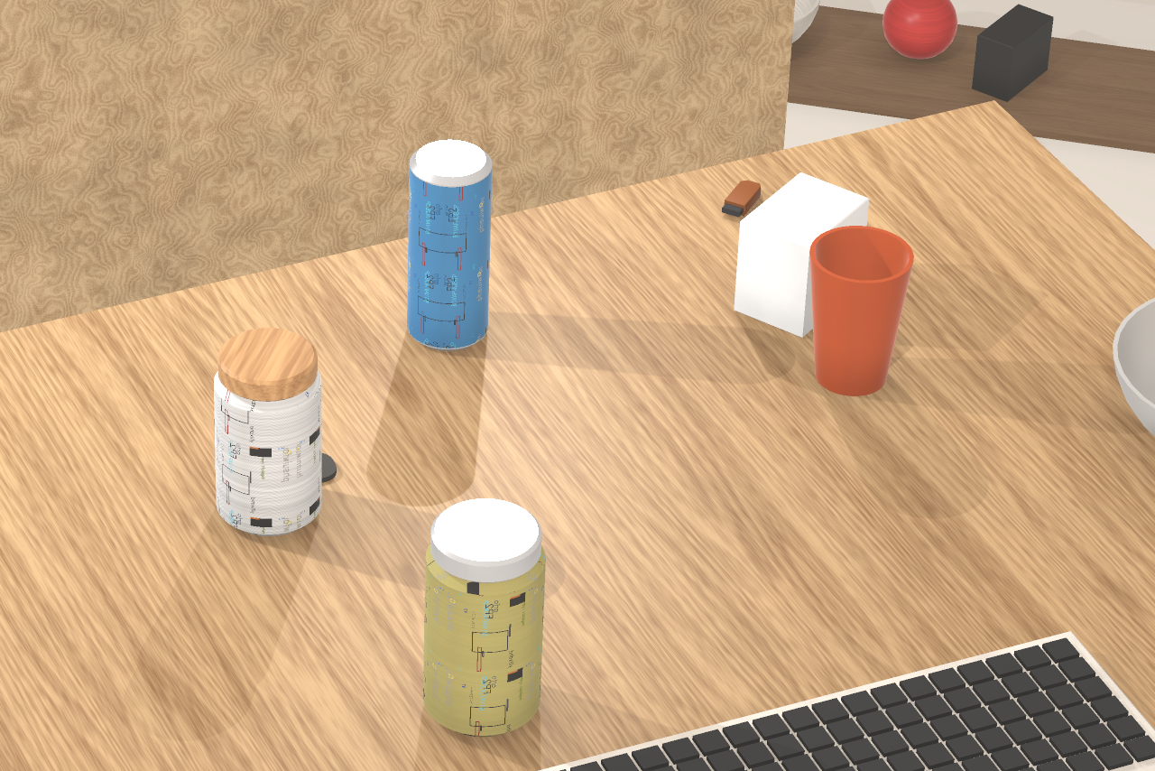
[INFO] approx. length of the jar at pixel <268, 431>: 0.4 feet
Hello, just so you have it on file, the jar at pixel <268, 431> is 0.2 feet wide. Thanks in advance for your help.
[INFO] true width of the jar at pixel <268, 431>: 0.2 feet
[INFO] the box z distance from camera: 8.2 feet
